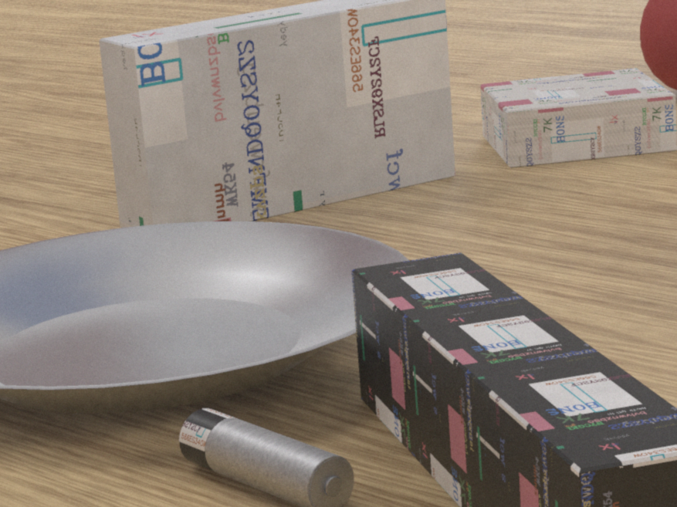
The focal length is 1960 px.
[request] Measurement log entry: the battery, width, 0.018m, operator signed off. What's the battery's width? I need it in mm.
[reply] 18 millimetres
